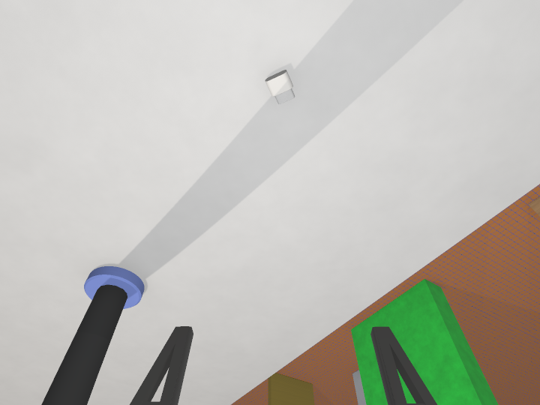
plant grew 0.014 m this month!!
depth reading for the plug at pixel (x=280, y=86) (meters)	0.34
